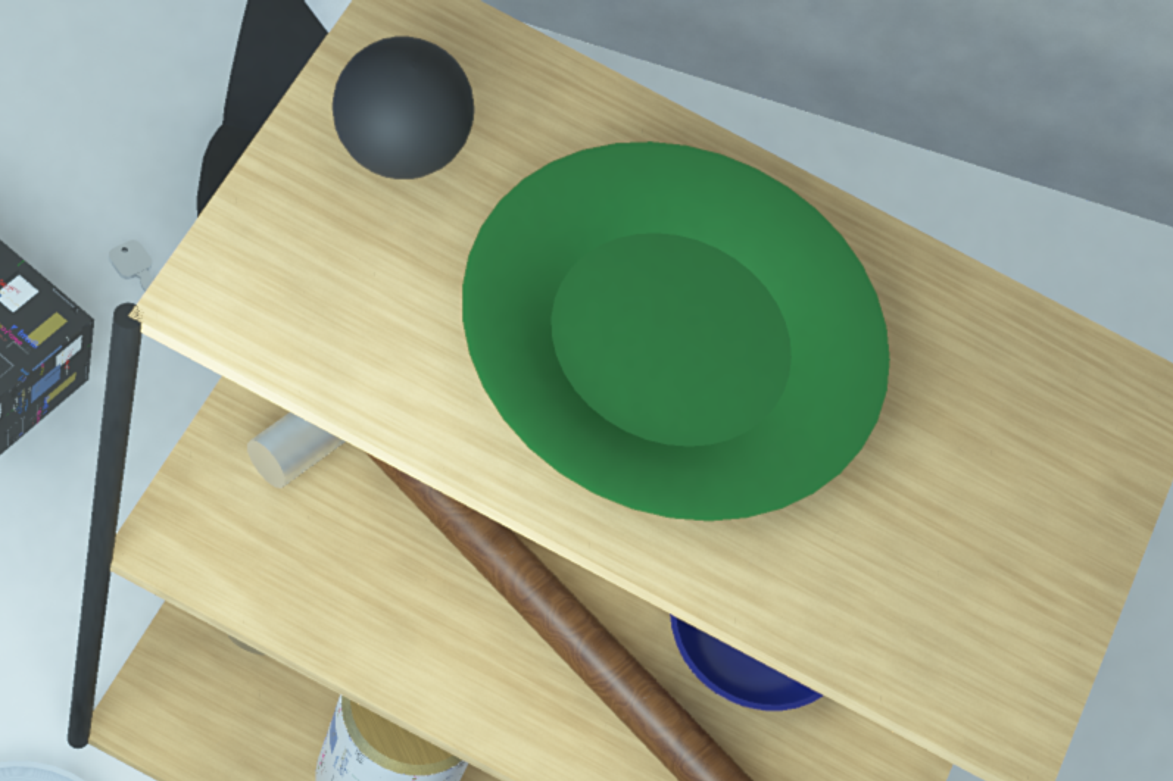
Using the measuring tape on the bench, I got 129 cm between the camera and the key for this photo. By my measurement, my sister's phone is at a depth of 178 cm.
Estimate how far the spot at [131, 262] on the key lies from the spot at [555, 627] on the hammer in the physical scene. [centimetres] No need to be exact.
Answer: 40 cm.
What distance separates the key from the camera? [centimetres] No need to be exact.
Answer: 129 cm.
